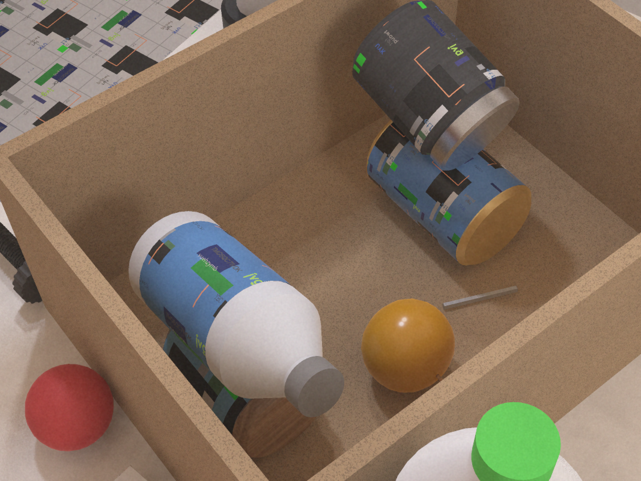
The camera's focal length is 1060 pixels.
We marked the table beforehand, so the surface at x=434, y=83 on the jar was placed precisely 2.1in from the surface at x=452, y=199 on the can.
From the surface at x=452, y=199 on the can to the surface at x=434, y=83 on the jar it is 2.1in.
